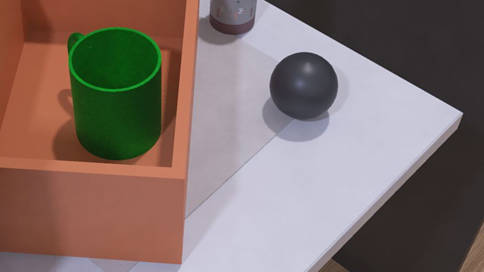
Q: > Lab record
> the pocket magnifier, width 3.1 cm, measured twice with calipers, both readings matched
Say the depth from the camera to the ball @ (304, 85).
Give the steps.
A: Actual size ≈ 6.5 cm
Edges: (269, 85), (337, 85)
Size in pixels = 337 − 269 = 68 px
Focal length ≈ 840 px
Distance = focal length × actual size ÷ size in pixels = 840 × 6.5 ÷ 68 = 80.3 cm
